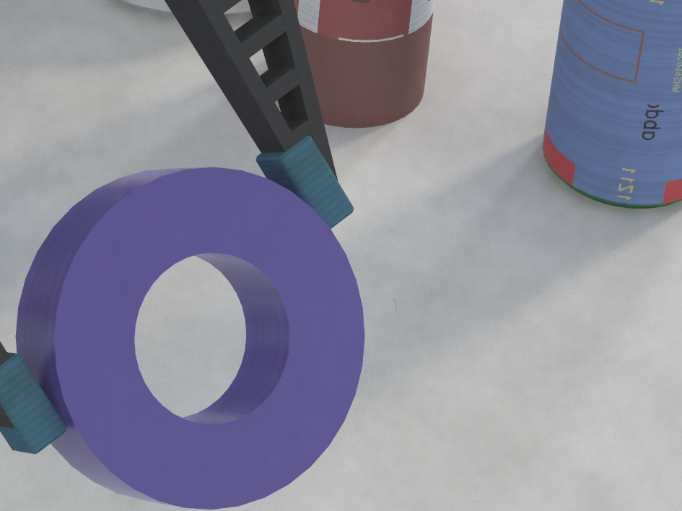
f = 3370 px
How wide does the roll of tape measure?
6.7 cm
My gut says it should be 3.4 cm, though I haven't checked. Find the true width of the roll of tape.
6.7 cm
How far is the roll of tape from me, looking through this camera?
63.6 cm
